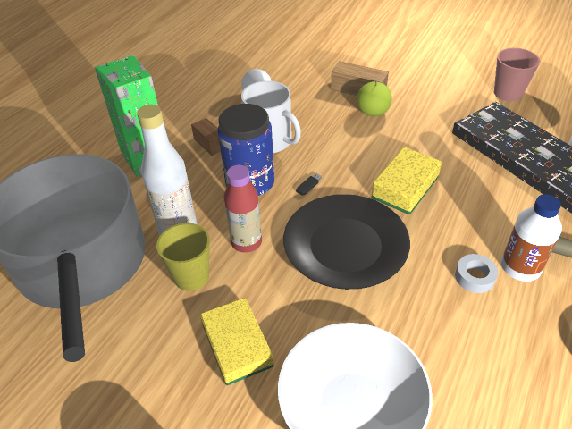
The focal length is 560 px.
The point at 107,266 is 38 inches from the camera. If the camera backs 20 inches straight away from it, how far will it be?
58 inches
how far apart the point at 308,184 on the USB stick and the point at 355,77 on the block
Around 14.1 inches
